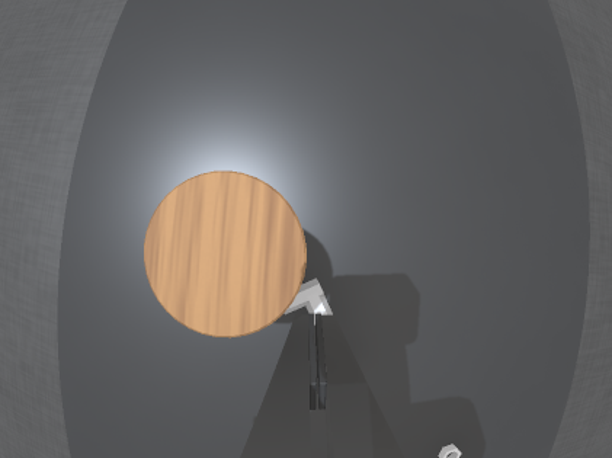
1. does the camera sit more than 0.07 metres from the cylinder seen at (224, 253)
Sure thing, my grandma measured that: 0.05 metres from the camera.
Nope.
